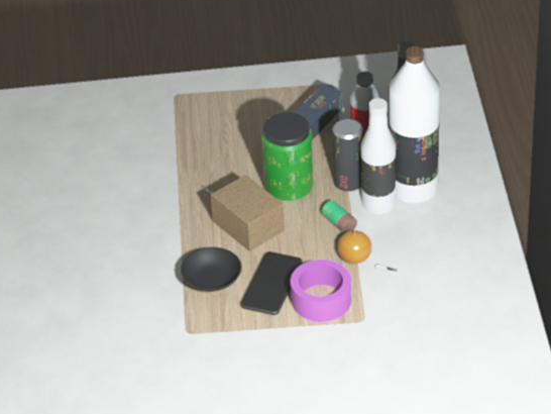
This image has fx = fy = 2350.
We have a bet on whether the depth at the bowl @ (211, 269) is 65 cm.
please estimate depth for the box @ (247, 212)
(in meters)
Approx. 4.11 m.
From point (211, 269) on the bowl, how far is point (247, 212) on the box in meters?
Approx. 0.12 m.
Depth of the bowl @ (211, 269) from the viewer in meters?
Approx. 4.1 m.
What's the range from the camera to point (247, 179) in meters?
Approx. 4.18 m.
